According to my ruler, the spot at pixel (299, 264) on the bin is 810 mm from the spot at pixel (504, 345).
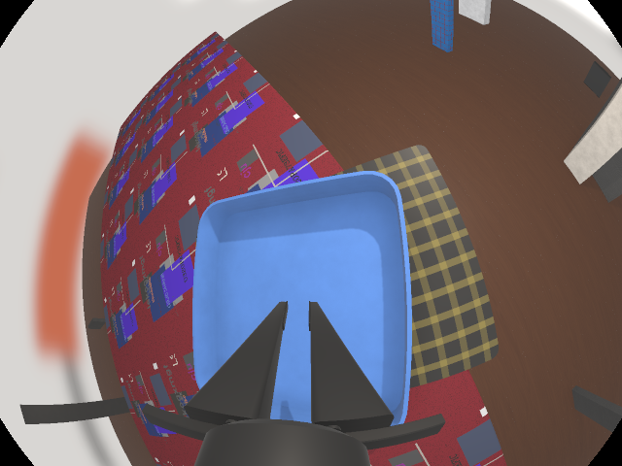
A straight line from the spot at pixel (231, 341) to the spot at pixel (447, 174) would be 856 mm long.
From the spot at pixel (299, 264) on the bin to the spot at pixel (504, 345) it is 810 mm.
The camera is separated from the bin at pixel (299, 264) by 220 mm.
